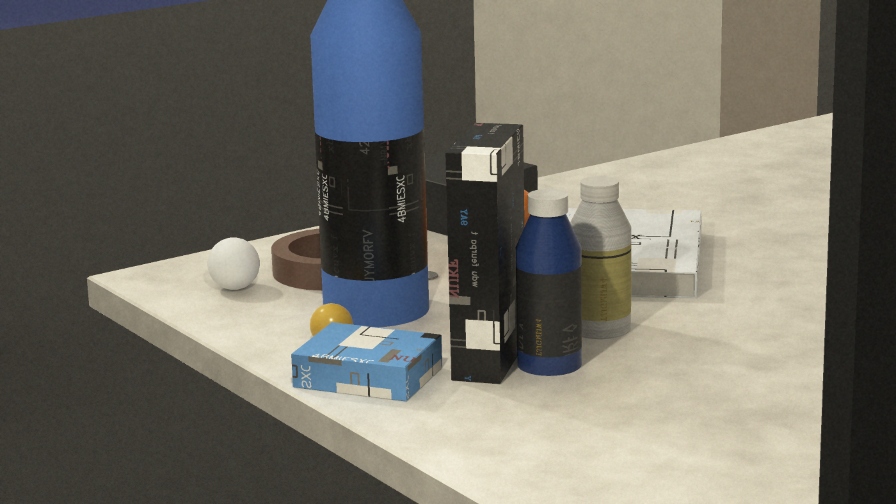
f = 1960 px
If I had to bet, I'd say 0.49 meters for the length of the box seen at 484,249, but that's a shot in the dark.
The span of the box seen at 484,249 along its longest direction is 0.2 meters.
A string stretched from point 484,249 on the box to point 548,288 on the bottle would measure 0.06 meters.
